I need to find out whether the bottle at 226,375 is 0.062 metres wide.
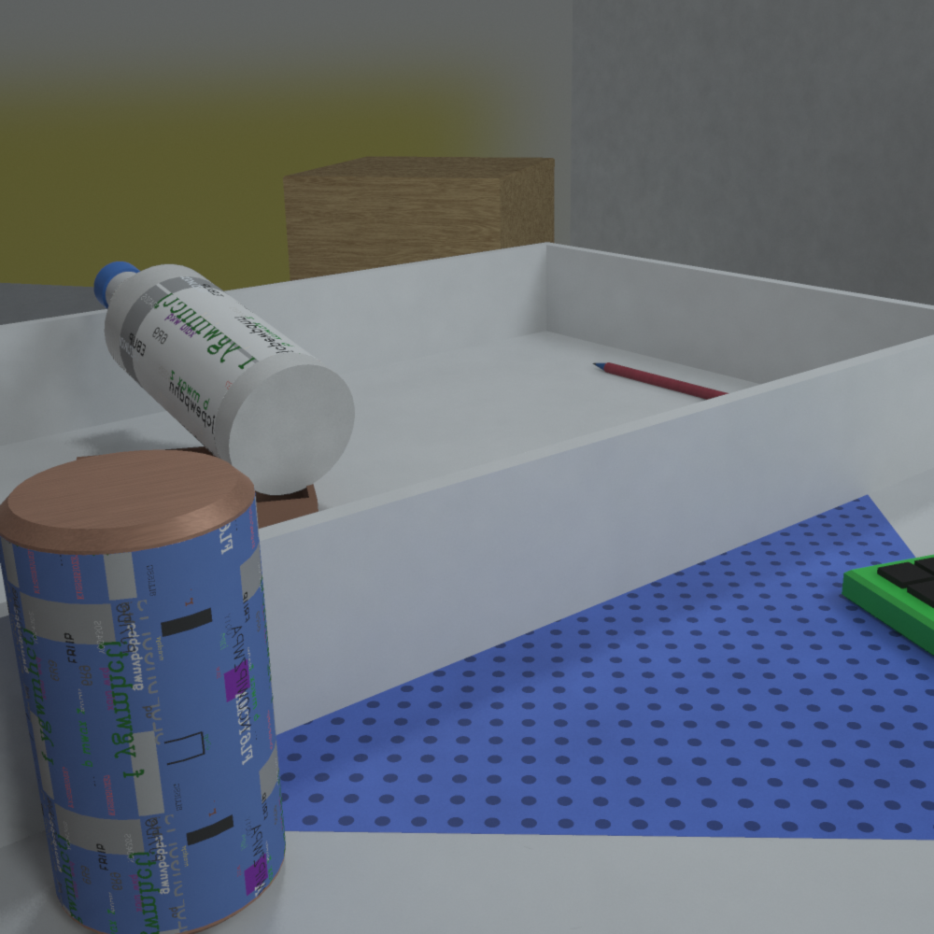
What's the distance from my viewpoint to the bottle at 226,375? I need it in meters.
0.55 metres
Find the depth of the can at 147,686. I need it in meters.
0.289 metres
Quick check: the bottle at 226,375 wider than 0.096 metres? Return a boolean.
false
